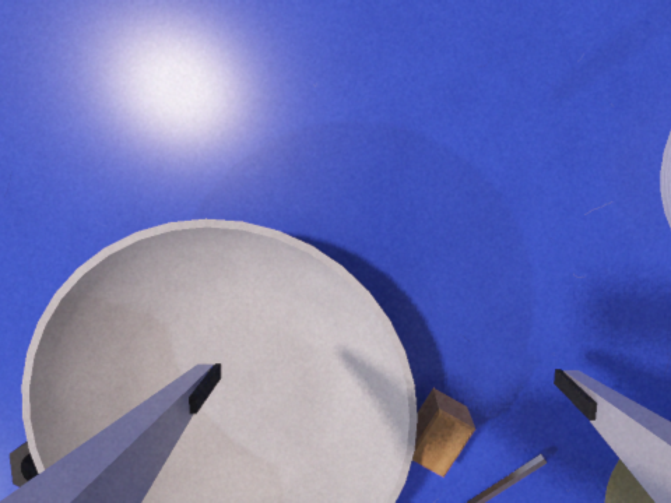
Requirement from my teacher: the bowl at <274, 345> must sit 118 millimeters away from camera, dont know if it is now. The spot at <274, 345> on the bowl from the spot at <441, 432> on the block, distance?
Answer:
Approx. 81 millimeters.
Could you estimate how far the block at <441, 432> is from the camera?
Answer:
Approx. 200 millimeters.
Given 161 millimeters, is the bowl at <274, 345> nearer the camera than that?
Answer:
No.
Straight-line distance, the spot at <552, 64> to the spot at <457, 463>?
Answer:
Approx. 183 millimeters.
